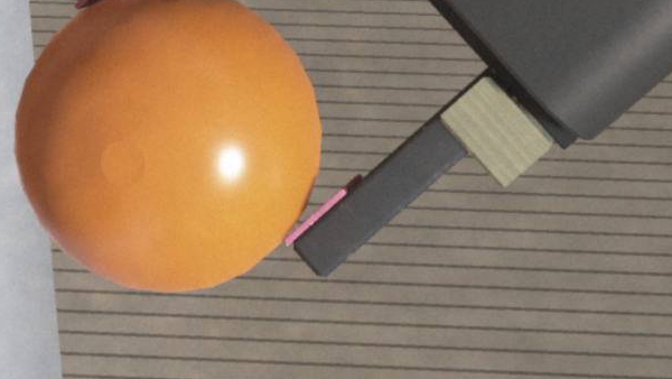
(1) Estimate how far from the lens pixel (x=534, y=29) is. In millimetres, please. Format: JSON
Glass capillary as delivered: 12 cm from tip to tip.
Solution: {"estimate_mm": 408}
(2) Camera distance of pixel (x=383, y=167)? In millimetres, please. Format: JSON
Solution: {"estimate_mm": 434}
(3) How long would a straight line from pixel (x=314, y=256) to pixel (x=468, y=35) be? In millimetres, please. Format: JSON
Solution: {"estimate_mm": 62}
